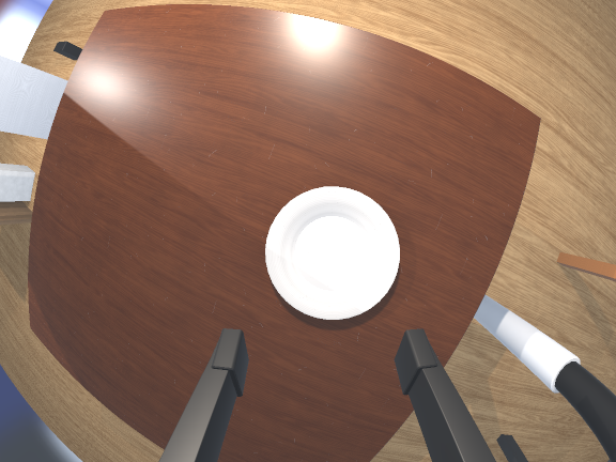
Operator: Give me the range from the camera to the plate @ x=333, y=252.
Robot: about 16 inches
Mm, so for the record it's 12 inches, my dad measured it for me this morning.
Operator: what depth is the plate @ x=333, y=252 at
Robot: 12 inches
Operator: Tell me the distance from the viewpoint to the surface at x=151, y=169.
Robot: about 13.2 inches
